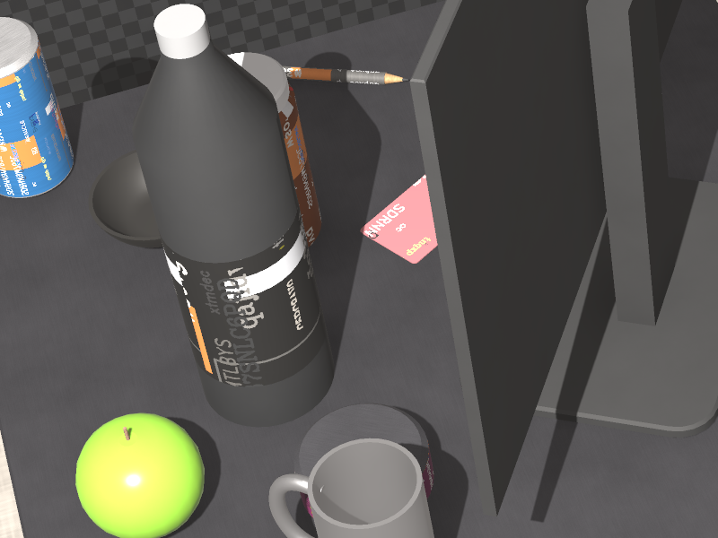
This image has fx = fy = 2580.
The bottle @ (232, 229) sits 1.54m from the camera.
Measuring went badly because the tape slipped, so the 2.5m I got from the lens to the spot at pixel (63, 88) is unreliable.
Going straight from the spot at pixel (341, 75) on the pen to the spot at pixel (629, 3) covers 0.44m.
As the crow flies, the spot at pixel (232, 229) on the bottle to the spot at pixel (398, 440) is 0.18m.
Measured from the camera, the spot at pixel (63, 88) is 2.32m away.
